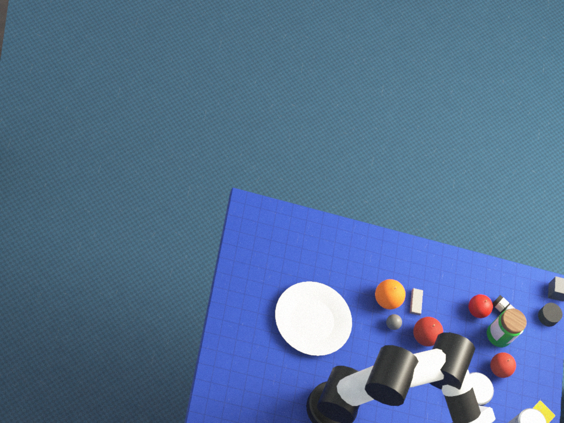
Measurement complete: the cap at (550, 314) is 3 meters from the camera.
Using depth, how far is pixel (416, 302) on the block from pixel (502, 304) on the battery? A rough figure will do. Straight line: 0.2 meters.
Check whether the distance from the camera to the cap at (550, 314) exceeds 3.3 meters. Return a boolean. False
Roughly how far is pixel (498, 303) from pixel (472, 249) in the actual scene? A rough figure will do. I get 0.8 meters.
